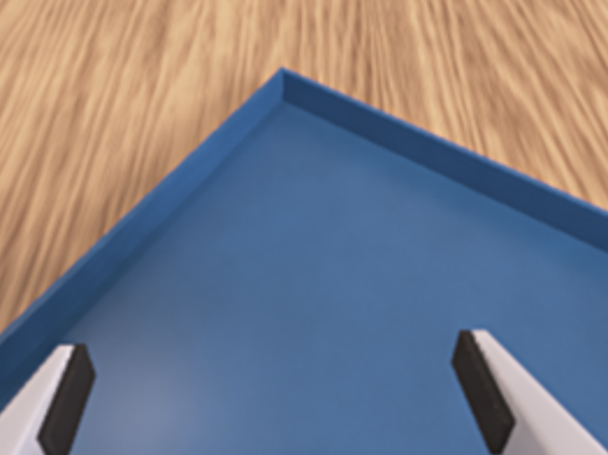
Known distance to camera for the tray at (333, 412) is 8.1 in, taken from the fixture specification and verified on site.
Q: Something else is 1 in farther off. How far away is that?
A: 9.1 in
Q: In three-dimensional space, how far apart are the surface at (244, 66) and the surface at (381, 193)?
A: ~5.7 in
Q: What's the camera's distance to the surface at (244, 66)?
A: ~13.2 in
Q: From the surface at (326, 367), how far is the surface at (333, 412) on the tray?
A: ~0.7 in
